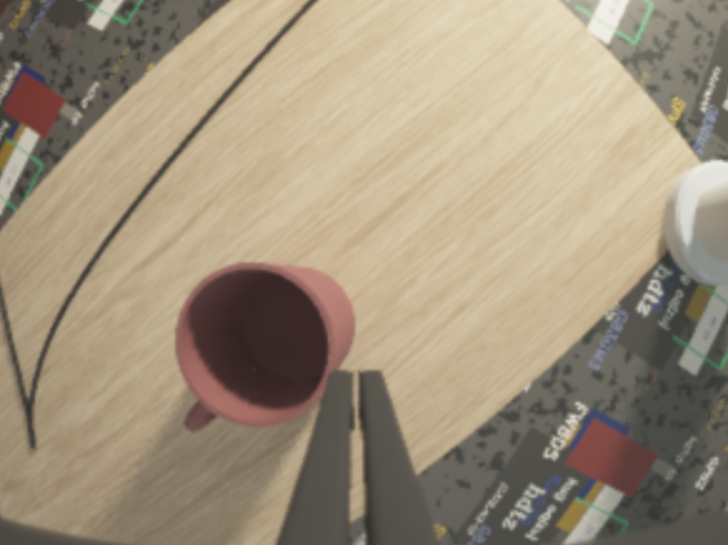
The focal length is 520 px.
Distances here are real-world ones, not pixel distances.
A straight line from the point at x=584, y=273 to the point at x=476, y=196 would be 92 mm long.
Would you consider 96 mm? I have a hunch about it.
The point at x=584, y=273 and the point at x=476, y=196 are 92 mm apart.
